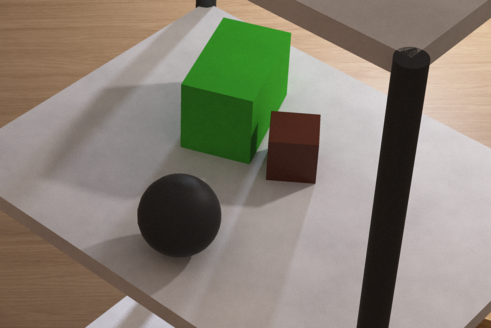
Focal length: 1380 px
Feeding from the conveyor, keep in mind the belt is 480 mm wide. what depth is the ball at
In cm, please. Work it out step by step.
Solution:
Actual size ≈ 5.6 cm
Endpoints: (137, 215), (221, 215)
Size in pixels = 221 − 137 = 84 px
Distance from the camera = focal length × actual size / size in pixels = 1380 × 5.6 / 84 = 92.0 cm
